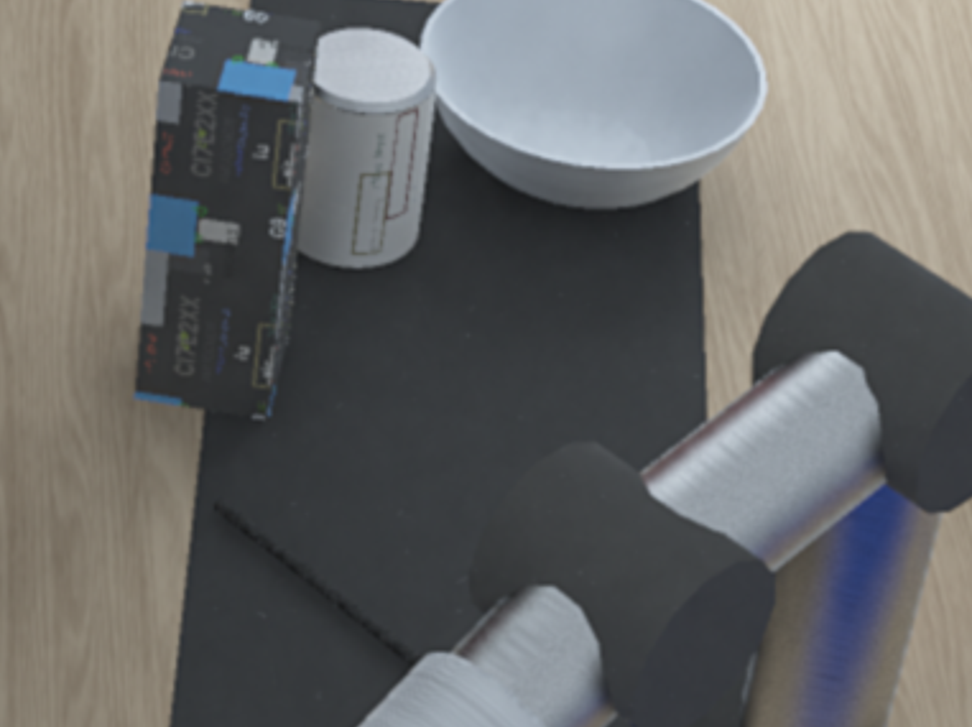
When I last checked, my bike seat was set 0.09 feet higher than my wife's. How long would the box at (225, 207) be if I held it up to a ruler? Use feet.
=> 0.7
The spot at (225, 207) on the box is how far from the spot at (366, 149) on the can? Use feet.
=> 0.5
